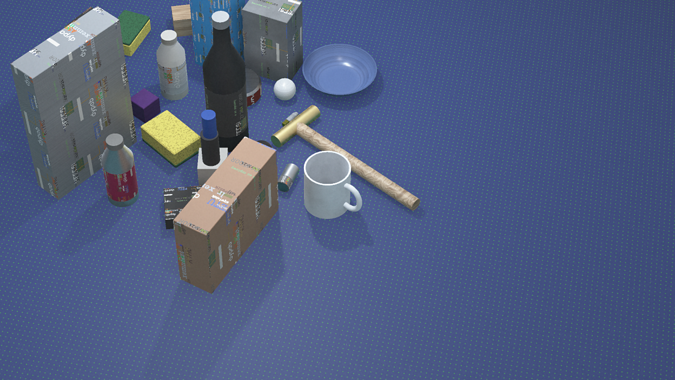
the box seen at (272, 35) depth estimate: 8.3 ft
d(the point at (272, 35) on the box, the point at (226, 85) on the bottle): 0.7 ft
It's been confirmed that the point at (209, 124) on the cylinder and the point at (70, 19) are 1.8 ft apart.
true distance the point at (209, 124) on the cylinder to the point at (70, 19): 1.8 ft
